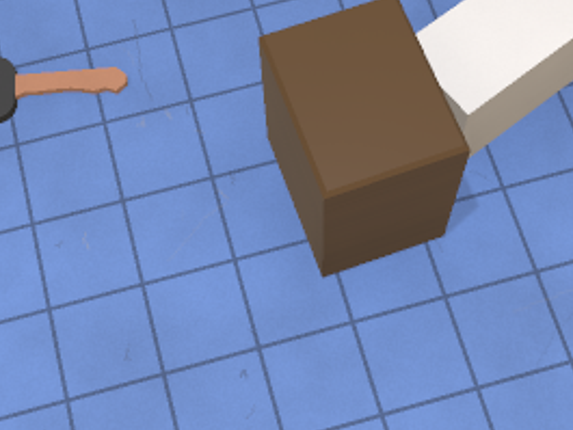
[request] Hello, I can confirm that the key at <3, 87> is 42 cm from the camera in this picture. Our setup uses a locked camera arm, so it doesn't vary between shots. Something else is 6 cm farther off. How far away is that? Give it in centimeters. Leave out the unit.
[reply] 48
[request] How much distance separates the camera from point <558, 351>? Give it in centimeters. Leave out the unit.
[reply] 38
